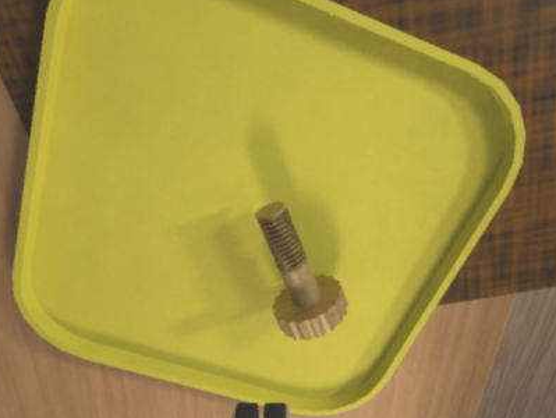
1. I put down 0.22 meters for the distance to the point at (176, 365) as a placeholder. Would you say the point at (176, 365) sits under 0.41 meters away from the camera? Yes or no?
Yes
